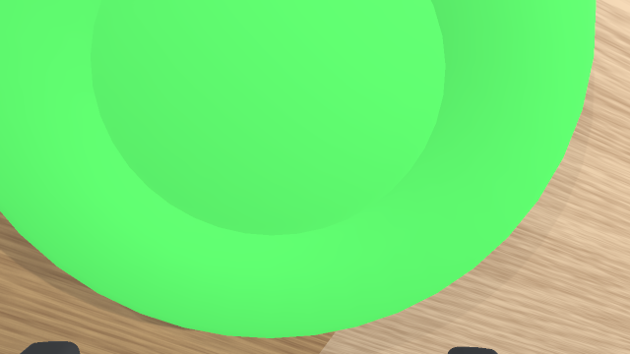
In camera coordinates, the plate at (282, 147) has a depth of 0.201 meters.
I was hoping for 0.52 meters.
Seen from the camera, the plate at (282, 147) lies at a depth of 0.201 meters.
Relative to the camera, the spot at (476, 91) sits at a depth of 0.19 meters.
